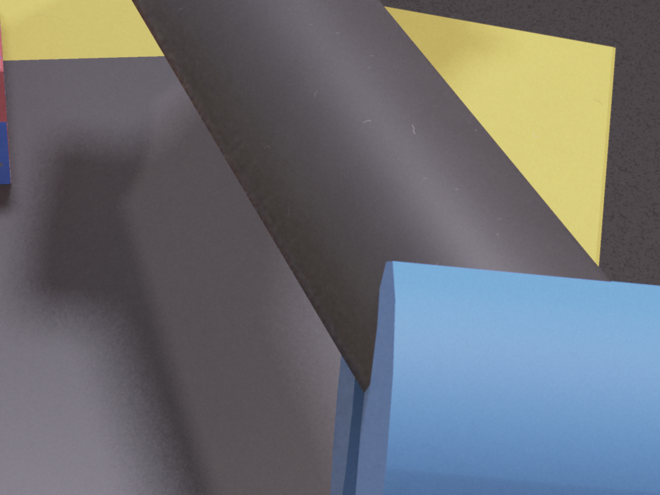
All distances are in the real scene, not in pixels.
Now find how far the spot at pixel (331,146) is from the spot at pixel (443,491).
about 129 mm

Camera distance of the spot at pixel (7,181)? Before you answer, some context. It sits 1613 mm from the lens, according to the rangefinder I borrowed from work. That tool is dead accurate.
1613 mm

